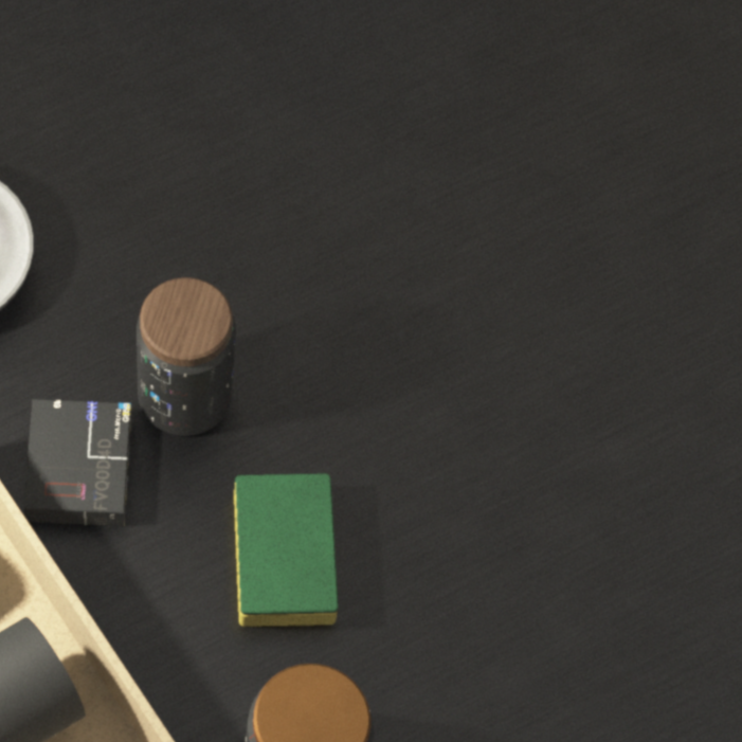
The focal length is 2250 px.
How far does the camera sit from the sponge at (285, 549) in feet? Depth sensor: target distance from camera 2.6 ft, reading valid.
The depth is 2.6 ft.

